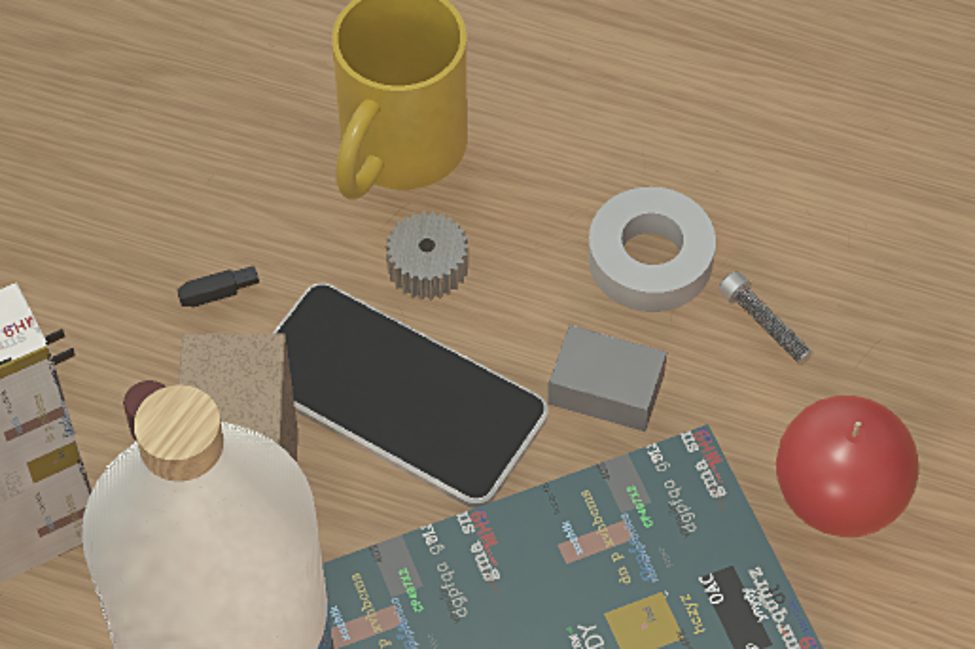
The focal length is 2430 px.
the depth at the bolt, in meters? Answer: Measured from the camera, the bolt is 1.23 m away.
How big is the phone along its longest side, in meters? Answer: The overall length of the phone works out to 0.14 m.
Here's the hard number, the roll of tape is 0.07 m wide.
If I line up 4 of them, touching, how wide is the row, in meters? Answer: It works out to 0.28 m.
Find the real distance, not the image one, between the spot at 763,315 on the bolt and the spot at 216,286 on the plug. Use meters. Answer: The straight-line distance between the spot at 763,315 on the bolt and the spot at 216,286 on the plug is 0.3 m.
